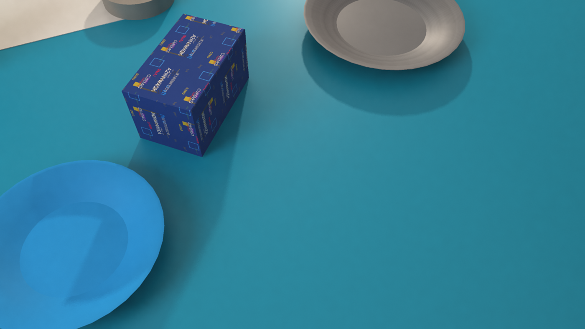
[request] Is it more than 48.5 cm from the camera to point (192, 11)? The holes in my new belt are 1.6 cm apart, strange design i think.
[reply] Yes.
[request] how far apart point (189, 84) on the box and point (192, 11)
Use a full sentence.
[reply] A straight line from point (189, 84) on the box to point (192, 11) would be 22.7 cm long.
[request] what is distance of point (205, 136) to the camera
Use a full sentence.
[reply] Along the camera's viewing axis, point (205, 136) is 48.2 cm out.
